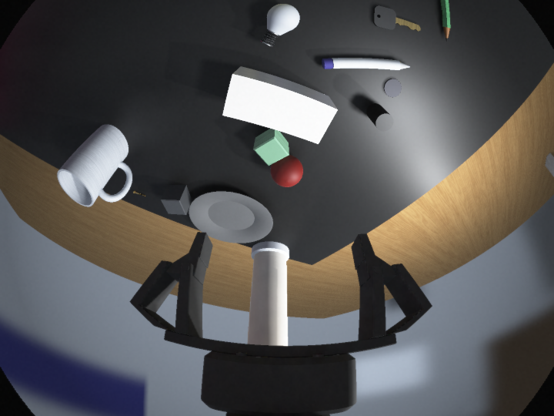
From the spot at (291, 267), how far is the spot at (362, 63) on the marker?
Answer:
2.076 metres
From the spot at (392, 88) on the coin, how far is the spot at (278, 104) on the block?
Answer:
0.14 metres
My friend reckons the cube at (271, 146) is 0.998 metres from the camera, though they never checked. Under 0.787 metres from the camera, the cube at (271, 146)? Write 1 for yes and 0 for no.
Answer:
1
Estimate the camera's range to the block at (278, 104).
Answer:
0.167 metres
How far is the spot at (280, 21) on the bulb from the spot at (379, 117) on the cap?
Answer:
0.139 metres
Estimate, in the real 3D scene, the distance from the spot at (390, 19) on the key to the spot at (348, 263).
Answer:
2.173 metres
